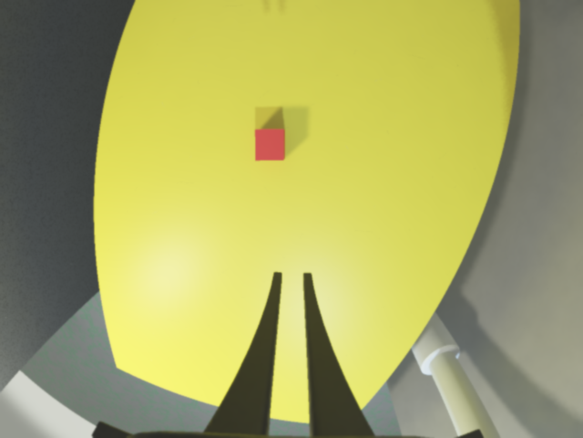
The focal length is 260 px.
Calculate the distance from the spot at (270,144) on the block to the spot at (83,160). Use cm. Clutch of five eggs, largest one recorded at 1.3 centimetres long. Straight line: 57.5 centimeters.
